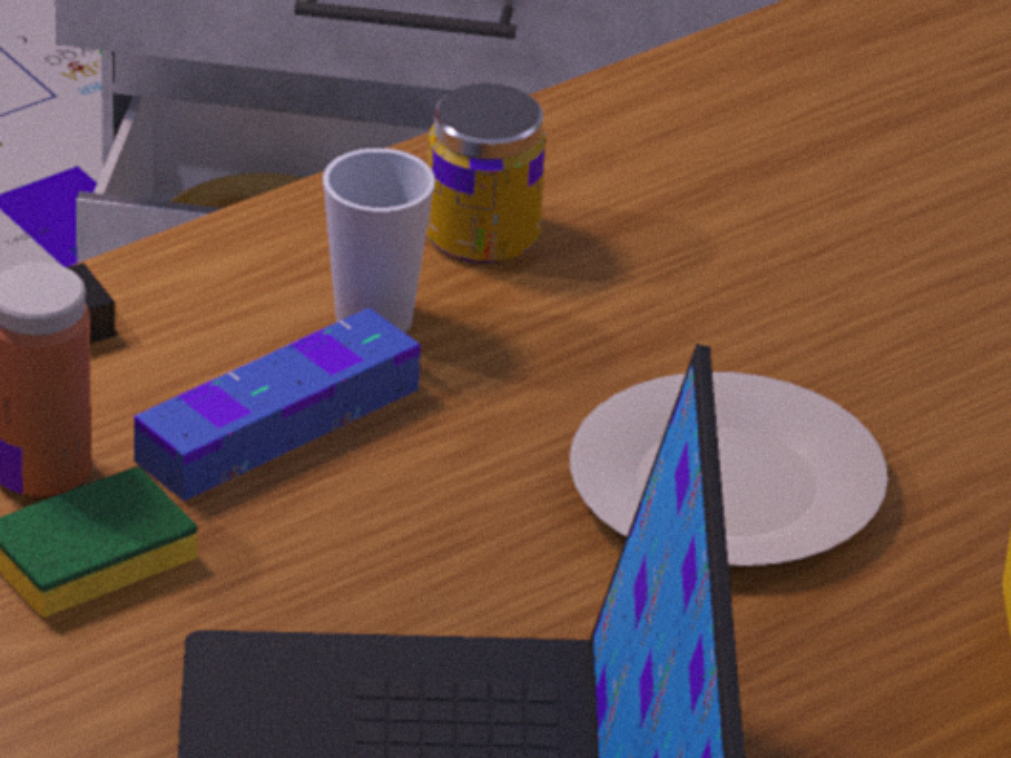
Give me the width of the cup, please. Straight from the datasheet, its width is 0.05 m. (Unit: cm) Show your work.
True size = 5.0 cm (from the question)
No estimate is needed, so the answer is 5.0 cm.
